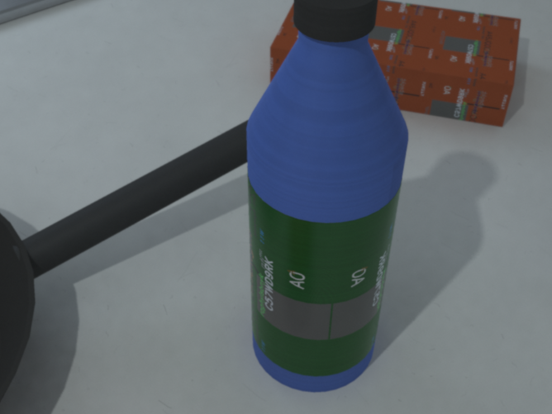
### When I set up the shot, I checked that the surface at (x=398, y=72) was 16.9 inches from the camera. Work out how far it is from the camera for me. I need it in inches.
16.9 inches.

